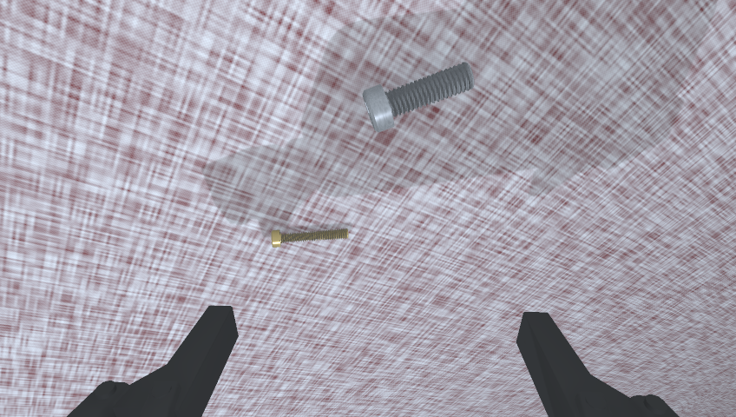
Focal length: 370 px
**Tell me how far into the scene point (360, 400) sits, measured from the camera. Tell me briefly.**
Estimated at 29.1 centimetres.

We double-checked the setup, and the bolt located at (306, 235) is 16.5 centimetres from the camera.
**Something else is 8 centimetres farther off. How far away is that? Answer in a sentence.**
Going by the figure you gave, it's 24.5 centimetres.

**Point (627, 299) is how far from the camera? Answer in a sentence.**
The depth is 27.1 centimetres.

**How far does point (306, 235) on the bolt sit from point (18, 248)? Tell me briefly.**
Straight line: 11.4 centimetres.

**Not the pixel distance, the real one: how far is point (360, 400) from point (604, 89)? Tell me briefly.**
26.5 centimetres

